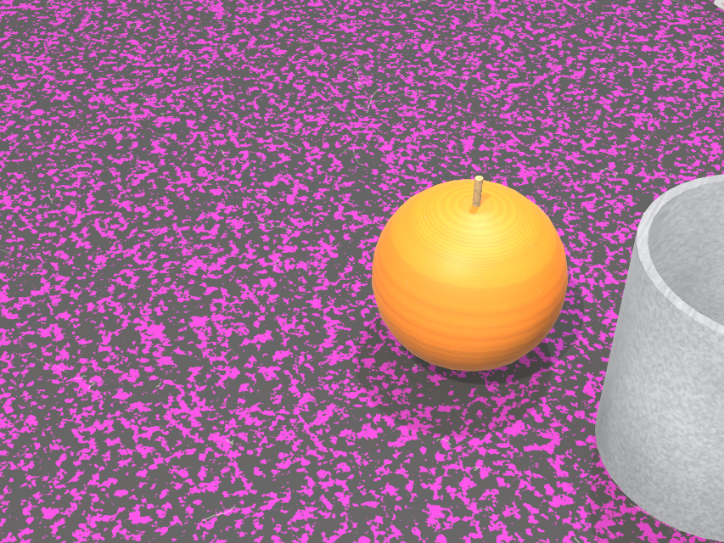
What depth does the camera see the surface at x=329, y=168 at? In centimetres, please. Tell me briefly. About 48.4cm.
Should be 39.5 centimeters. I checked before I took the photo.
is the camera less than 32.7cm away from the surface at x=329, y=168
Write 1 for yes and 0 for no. 0
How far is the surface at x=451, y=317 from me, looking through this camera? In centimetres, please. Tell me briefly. It's 29.9cm away.
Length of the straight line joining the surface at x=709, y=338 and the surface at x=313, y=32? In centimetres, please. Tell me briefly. 24.8cm
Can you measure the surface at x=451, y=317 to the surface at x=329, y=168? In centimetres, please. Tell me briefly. 11.1cm
